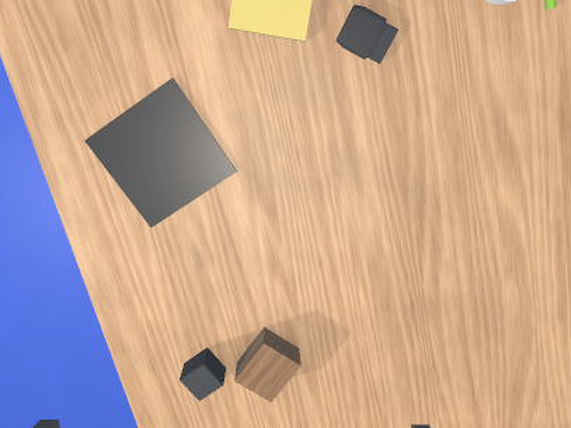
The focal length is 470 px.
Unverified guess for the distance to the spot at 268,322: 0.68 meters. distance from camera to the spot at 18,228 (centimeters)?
121 centimeters
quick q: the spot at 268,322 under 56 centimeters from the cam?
yes
